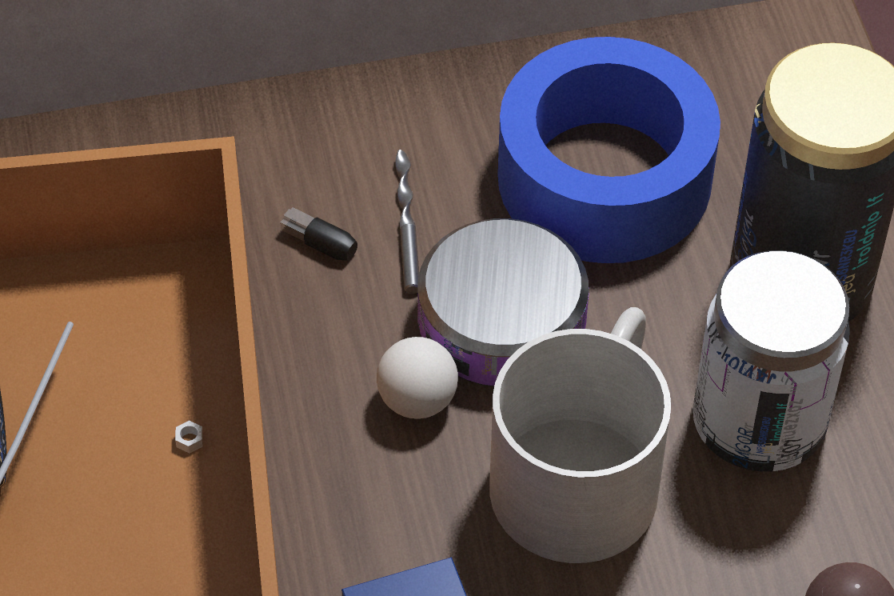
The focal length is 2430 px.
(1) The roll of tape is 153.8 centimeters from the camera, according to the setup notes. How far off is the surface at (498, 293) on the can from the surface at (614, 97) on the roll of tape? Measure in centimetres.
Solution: 18.3 centimeters
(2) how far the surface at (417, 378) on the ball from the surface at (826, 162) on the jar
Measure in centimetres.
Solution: 26.1 centimeters
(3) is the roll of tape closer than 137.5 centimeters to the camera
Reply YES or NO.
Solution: NO
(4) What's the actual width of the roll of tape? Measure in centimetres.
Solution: 13.1 centimeters
